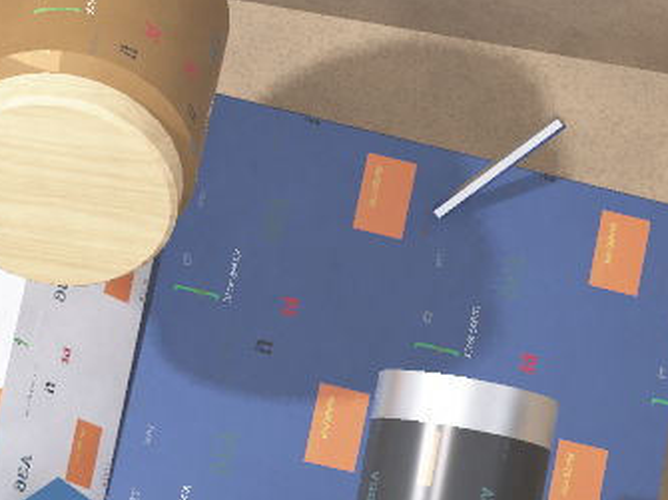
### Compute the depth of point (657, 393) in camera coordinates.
Depth: 137cm.

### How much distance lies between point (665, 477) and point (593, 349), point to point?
About 7cm.

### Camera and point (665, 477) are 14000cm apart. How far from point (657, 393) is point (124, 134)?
It comes to 25cm.

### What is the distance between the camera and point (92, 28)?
About 122cm from the camera.

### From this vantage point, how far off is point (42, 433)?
Somewhere near 131cm.

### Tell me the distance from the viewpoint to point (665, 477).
That 14000cm doesn't fit this picture. I'd estimate 141cm.

